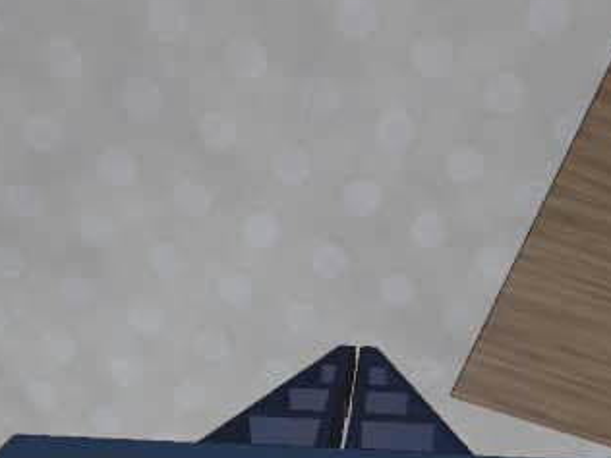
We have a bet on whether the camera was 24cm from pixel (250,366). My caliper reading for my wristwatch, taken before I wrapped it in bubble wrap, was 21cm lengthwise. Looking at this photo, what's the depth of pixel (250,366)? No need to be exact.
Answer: 30cm
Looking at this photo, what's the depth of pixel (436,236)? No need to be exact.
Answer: 25cm
